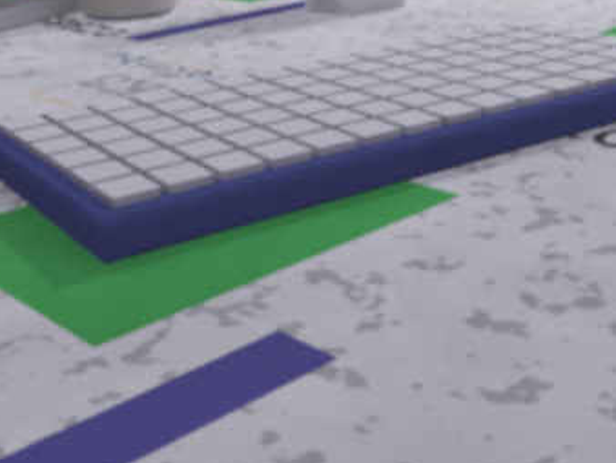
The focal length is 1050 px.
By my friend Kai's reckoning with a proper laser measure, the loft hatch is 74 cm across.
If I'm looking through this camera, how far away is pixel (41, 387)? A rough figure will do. 25 cm.
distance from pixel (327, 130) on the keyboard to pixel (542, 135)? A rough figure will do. 9 cm.
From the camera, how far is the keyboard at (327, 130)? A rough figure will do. 37 cm.
